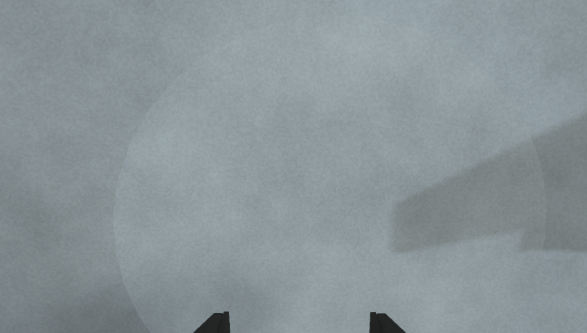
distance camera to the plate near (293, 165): 12.7 cm
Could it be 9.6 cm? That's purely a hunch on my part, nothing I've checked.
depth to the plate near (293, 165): 12.7 cm
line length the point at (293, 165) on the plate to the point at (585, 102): 8 cm
